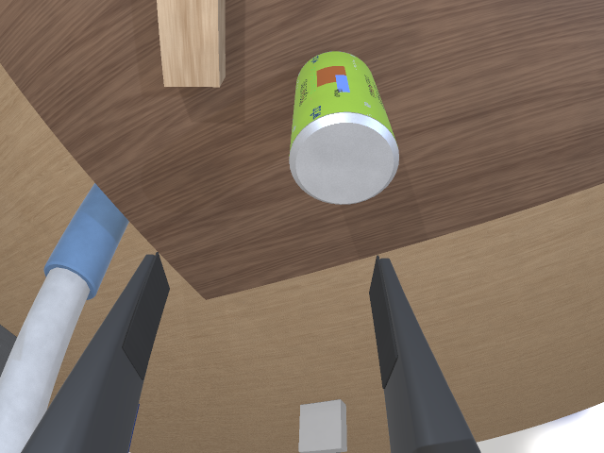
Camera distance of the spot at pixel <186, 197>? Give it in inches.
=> 15.7 in
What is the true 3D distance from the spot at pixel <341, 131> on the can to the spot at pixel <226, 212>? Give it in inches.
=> 9.2 in
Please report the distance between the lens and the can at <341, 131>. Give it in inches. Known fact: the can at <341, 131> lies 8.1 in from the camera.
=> 8.1 in
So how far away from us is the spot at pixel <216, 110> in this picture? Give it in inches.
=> 12.9 in
